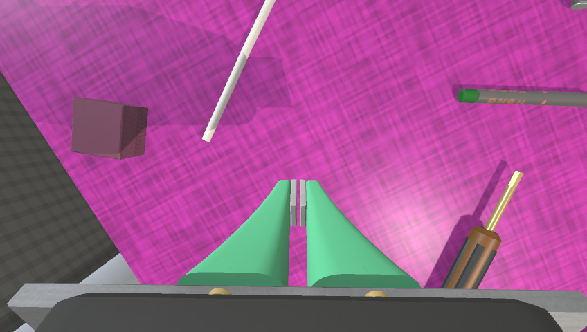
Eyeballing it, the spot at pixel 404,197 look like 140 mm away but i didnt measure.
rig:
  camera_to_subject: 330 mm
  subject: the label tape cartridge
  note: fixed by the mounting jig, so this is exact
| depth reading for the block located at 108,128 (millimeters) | 150 |
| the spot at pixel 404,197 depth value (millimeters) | 181 |
